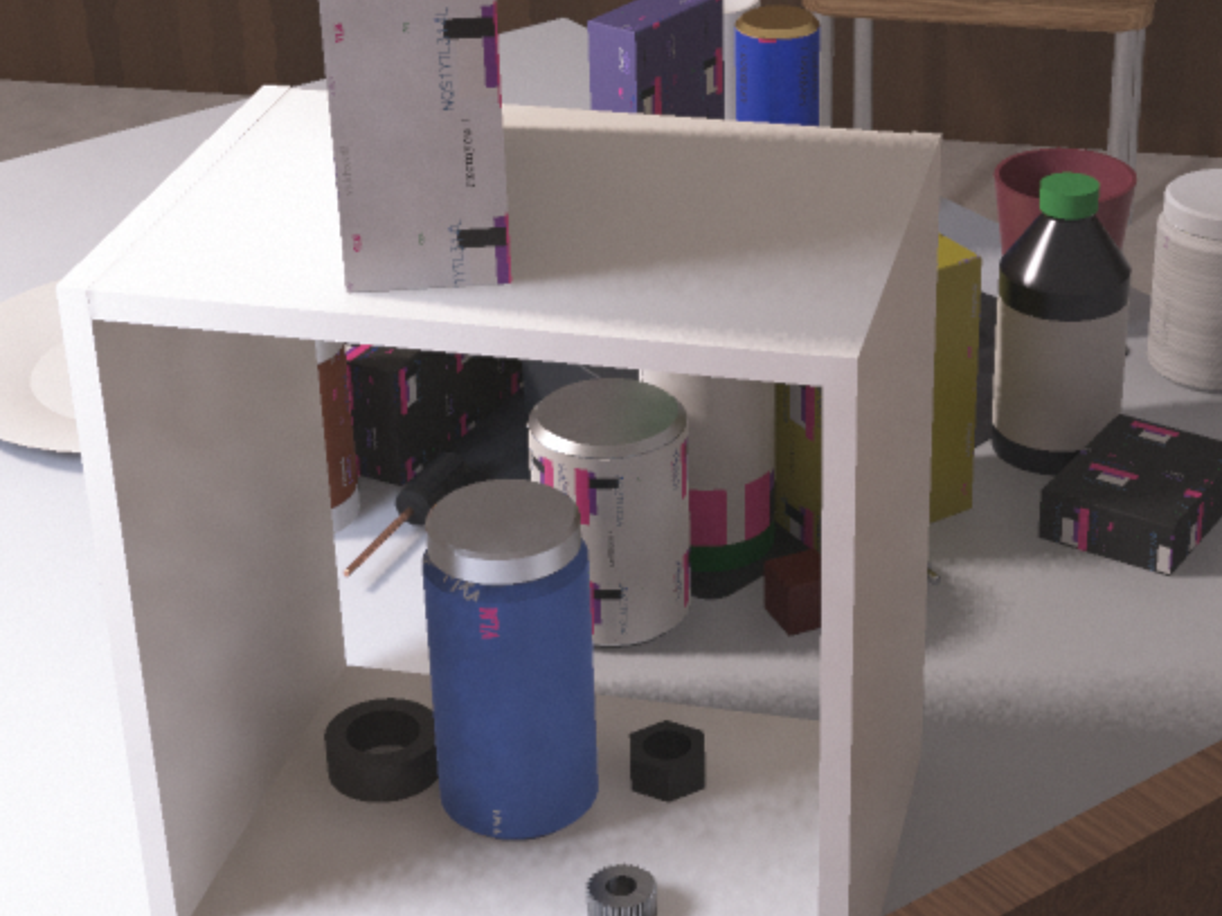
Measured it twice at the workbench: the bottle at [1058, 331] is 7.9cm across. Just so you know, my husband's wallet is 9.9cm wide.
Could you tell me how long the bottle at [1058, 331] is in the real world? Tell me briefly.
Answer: 19.2cm end to end.
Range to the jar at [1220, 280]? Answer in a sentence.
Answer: The depth is 164.8cm.
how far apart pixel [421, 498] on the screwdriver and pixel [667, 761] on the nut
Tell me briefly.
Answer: Straight line: 32.6cm.
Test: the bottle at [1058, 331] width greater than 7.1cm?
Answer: yes
